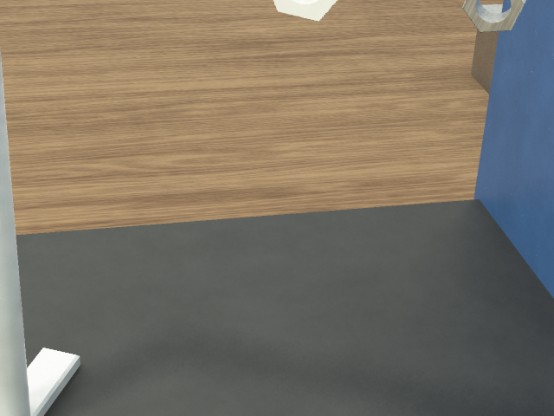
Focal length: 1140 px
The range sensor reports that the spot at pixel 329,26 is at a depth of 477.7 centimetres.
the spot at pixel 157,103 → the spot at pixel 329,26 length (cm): 104.3
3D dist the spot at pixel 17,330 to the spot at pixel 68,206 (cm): 252.9
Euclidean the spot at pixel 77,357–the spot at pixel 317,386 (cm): 22
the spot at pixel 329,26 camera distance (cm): 477.7
